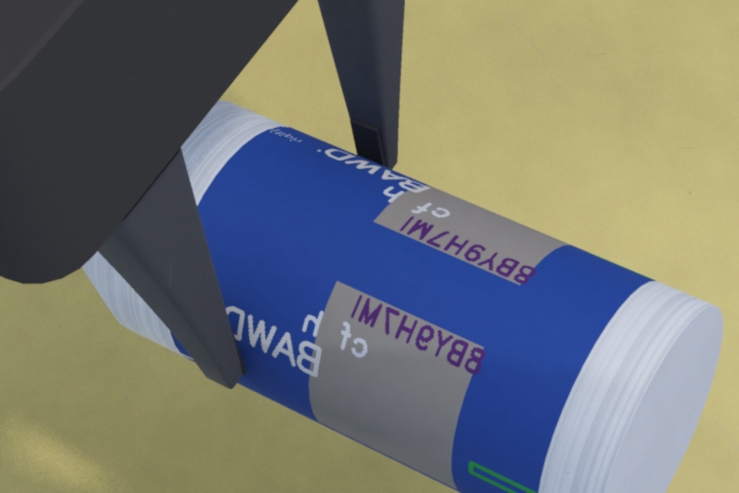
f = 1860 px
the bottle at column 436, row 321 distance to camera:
42 cm
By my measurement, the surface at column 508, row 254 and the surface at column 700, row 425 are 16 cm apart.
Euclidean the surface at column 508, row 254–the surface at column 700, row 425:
16 cm
